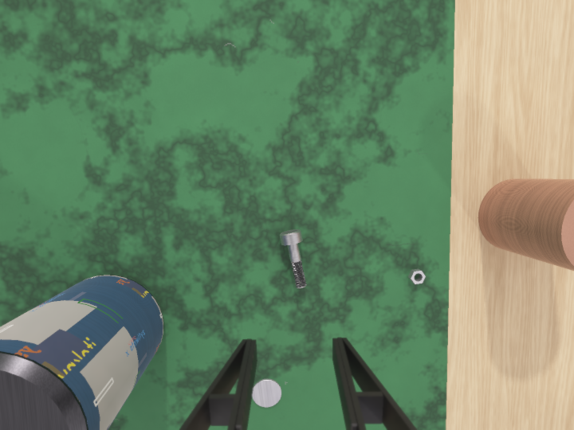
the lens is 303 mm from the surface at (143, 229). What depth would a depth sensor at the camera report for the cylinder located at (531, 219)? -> ~260 mm.
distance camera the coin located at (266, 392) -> ~326 mm.
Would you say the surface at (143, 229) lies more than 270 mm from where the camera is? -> Yes.
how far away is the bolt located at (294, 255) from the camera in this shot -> ~300 mm.
